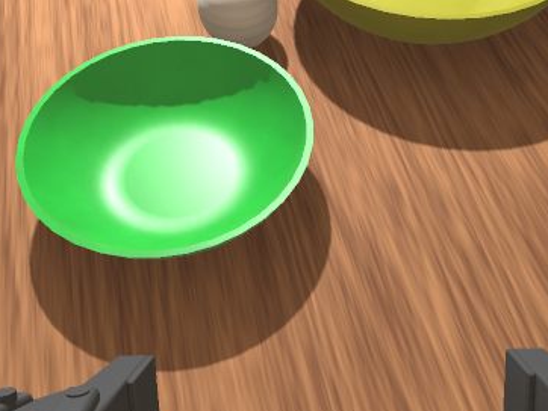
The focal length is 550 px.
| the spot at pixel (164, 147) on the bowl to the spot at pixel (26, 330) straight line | 105 mm |
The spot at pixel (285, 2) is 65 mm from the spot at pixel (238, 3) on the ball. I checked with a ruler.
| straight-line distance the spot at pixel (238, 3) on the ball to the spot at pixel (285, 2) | 65 mm |
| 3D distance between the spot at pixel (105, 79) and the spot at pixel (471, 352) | 210 mm |
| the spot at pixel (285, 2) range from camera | 348 mm |
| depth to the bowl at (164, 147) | 279 mm |
